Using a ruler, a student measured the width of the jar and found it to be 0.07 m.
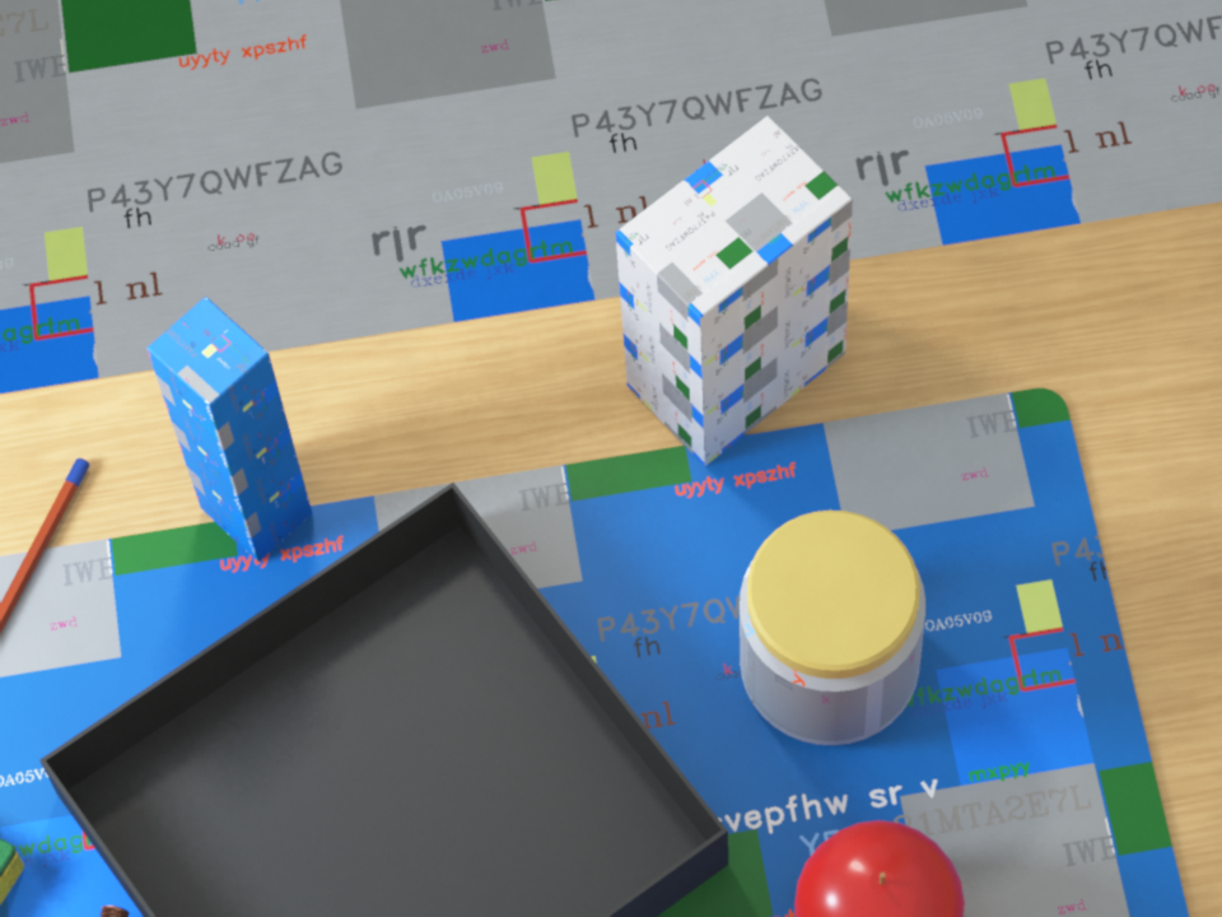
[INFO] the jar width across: 0.07 m
